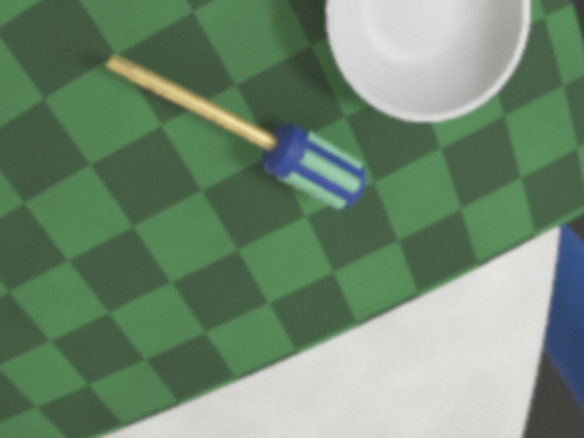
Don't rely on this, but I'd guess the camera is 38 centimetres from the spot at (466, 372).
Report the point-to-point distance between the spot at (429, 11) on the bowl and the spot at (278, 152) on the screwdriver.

Approximately 8.9 centimetres.

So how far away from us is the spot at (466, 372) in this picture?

37.7 centimetres or so.

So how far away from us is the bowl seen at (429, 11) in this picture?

I'd estimate 26.4 centimetres.

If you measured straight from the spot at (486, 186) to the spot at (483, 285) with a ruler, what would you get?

The distance is about 6 centimetres.

